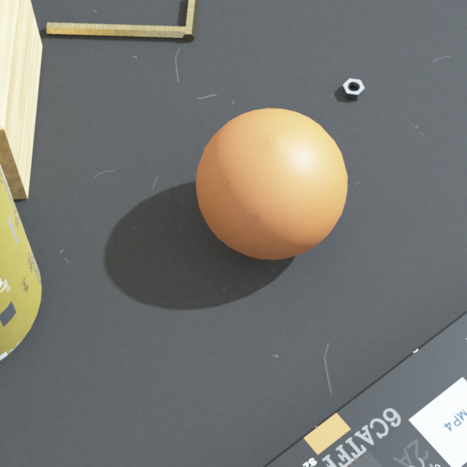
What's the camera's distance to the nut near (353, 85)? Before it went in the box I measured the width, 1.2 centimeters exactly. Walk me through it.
True span = 1.2 cm, as given
Opposite edges: (342, 88), (364, 91)
Apparent span = sqrt((364 - 342)^2 + (91 - 88)^2) = 22 px
Focal length ≈ 1030 px
Distance from the camera = focal length * true span / apparent span = 1030 * 1.2 / 22 = 56.2 cm
